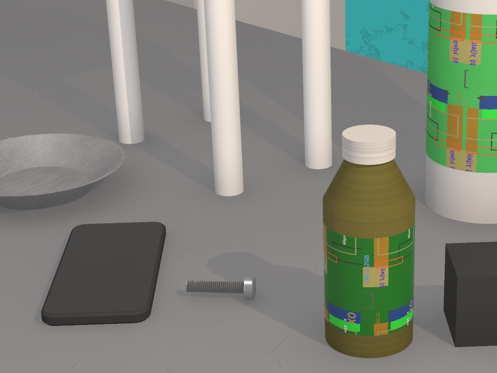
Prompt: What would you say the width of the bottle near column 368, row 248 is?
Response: Maybe 52 mm.

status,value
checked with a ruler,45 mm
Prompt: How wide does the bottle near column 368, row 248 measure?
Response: Based on your figure, 45 mm.

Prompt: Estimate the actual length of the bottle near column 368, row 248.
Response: 117 mm end to end.

